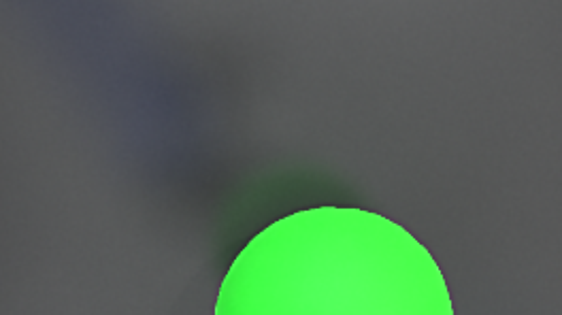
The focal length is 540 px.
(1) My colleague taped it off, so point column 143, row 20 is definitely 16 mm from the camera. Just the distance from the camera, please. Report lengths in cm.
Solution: That 16 mm doesn't fit this picture. I'd estimate 15.9 cm.
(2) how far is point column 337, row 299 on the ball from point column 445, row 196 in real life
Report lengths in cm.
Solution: ~7.9 cm
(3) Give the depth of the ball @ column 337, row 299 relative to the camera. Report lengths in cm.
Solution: ~11.7 cm
